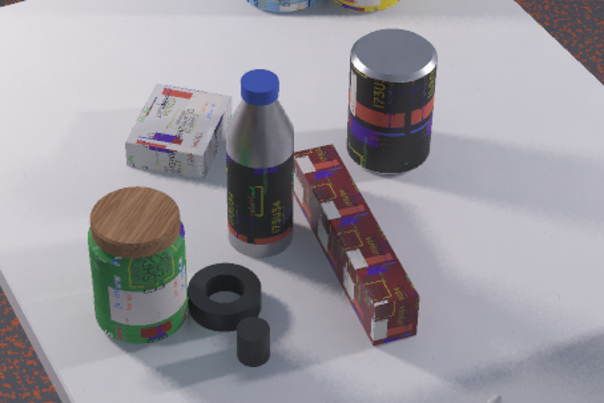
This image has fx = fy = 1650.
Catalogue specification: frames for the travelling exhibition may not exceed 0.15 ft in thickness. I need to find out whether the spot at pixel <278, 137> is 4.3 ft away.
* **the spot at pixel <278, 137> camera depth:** 4.2 ft
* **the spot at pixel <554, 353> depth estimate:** 4.2 ft
